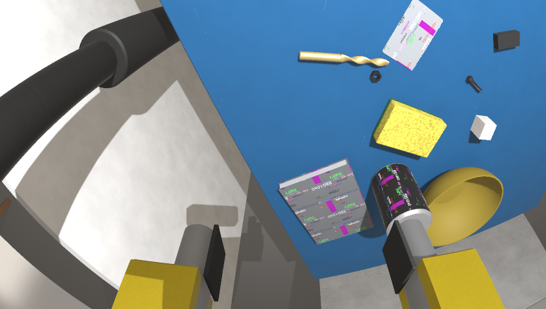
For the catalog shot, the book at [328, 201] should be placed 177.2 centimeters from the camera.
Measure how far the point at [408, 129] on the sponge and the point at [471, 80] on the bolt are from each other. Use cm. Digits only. 12.8
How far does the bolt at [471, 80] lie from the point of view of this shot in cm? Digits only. 30.6
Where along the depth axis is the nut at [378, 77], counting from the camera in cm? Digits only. 32.5
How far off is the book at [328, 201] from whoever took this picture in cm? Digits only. 44.7
